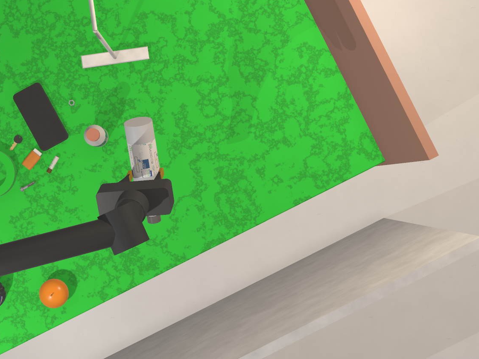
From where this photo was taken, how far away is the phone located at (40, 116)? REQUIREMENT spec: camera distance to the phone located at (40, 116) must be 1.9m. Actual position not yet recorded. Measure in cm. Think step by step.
True size ≈ 7.4 cm
Edges: (26, 124), (54, 109)
Size in pixels = √((54 - 26)² + (124 - 109)²) = 32 px
Focal length ≈ 1000 px
Depth = focal length × true size / size in pixels = 1000 × 7.4 / 32 = 231.2 cm
